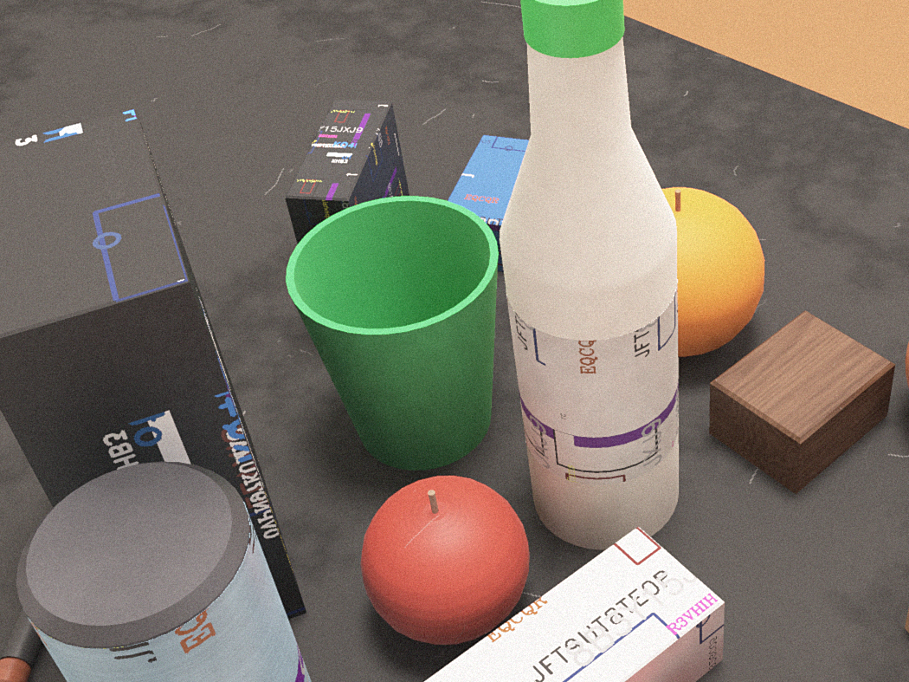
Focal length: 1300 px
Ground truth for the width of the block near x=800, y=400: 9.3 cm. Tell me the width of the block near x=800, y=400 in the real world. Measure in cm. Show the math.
Physical span: about 9.3 cm (as stated)
No estimate is needed, so the answer is 9.3 cm.
